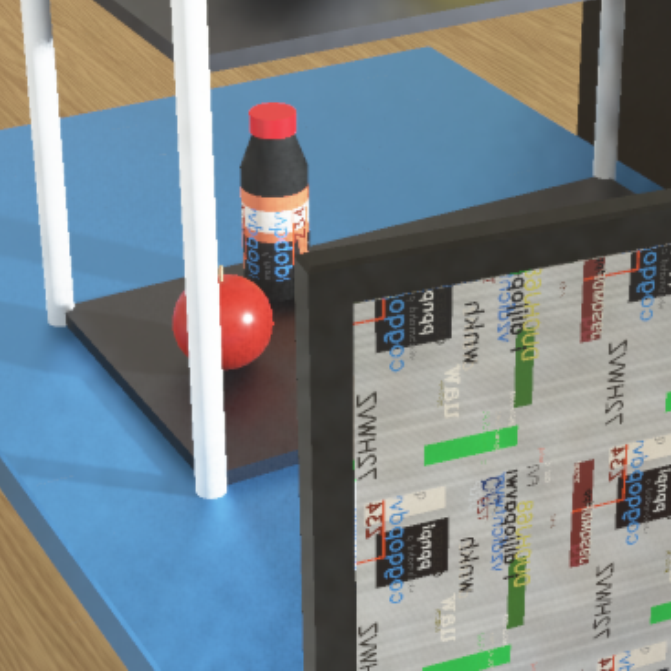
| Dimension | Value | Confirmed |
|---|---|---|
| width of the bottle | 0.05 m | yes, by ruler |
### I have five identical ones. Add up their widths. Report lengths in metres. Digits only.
0.25

